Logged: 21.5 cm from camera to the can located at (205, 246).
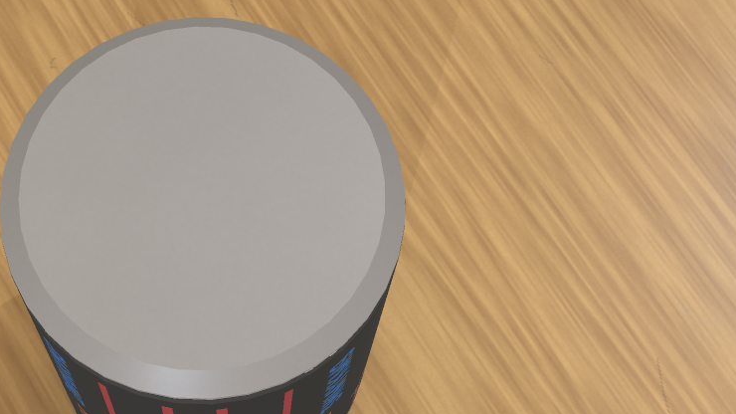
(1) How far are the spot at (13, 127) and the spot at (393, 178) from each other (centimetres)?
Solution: around 11.7 centimetres
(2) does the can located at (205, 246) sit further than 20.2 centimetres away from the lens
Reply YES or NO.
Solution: YES
